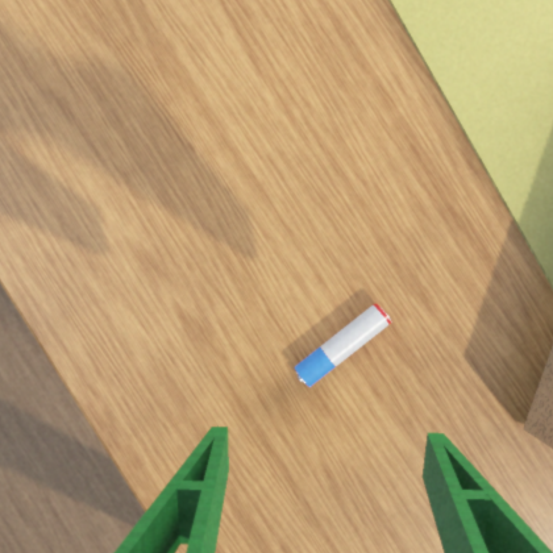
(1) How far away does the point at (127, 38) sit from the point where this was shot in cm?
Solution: roughly 24.6 cm
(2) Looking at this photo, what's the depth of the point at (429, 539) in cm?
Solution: roughly 24 cm
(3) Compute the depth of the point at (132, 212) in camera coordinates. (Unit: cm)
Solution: roughly 24.6 cm
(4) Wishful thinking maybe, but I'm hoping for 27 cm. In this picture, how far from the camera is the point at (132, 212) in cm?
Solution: roughly 24.6 cm
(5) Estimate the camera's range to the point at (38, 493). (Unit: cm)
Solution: roughly 113.6 cm
